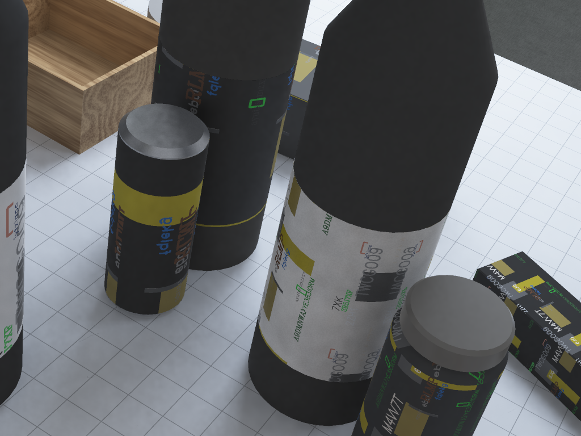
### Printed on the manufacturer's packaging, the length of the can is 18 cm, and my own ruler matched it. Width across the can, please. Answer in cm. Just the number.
6.7

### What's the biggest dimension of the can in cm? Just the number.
18

